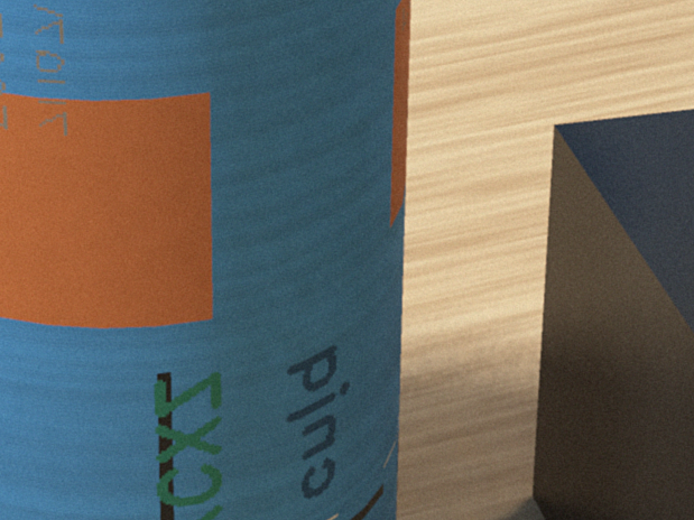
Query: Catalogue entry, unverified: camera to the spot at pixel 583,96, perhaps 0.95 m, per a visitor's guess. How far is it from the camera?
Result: 0.495 m
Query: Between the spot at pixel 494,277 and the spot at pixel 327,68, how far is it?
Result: 0.149 m
